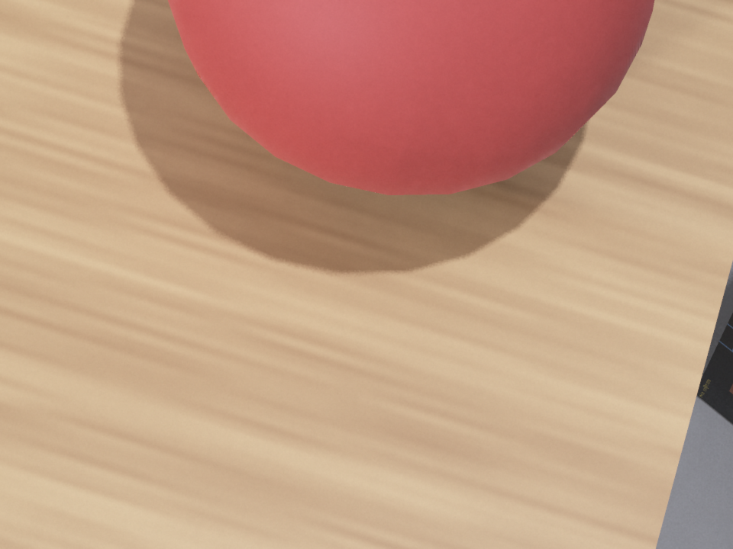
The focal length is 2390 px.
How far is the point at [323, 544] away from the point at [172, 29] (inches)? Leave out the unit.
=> 3.1
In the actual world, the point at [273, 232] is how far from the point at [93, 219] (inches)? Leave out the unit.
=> 0.9
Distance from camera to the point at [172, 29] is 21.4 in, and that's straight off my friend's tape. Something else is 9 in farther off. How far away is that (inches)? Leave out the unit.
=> 30.4
